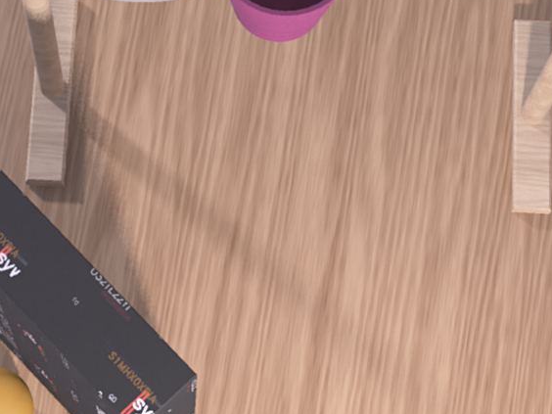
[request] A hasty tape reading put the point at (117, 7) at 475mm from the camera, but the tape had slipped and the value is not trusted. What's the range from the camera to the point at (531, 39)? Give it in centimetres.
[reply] 157.8 centimetres
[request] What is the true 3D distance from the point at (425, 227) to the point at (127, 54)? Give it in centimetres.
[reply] 27.7 centimetres
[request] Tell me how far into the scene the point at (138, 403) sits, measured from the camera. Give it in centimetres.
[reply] 119.6 centimetres
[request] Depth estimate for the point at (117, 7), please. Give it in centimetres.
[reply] 158 centimetres
